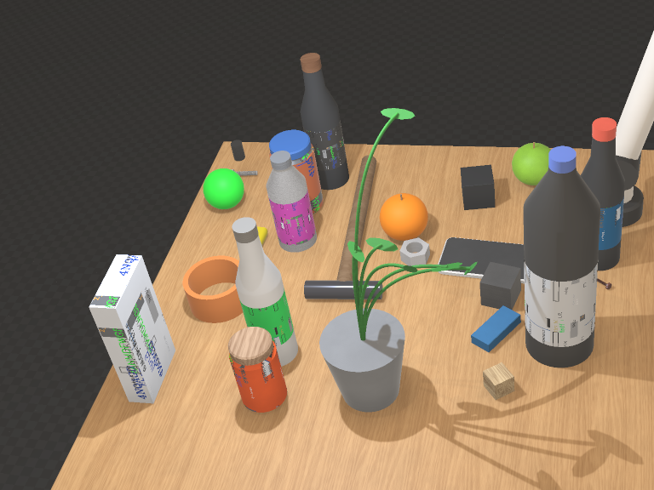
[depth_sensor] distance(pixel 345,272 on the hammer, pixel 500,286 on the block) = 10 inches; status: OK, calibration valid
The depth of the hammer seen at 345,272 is 63.5 inches.
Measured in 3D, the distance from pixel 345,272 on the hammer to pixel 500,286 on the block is 10 inches.
